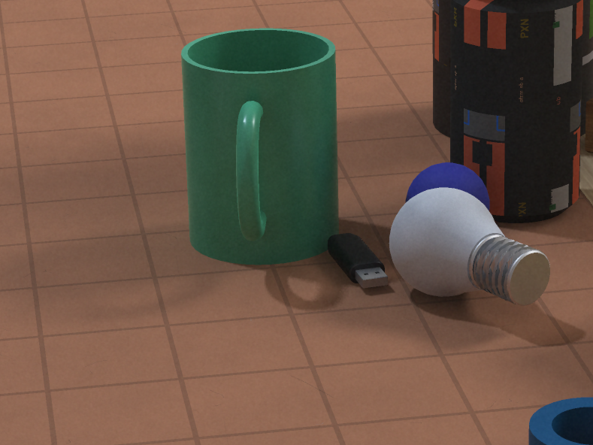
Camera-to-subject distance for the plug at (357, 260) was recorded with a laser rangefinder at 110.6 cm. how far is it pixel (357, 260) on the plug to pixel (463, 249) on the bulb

7.4 cm

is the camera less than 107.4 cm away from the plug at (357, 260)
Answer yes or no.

no

